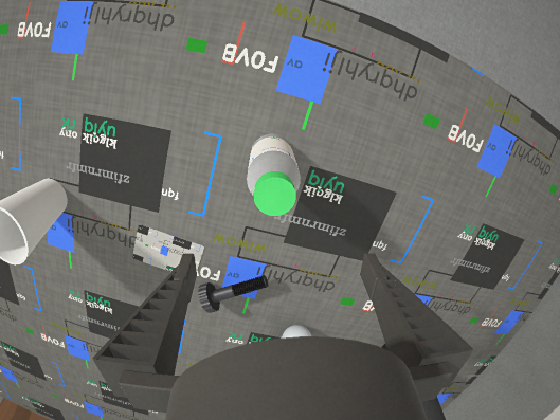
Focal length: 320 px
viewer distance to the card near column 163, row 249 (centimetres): 37
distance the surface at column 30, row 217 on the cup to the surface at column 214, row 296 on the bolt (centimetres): 24
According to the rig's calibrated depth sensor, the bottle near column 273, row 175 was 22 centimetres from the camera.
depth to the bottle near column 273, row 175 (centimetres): 22
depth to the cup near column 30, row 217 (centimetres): 25
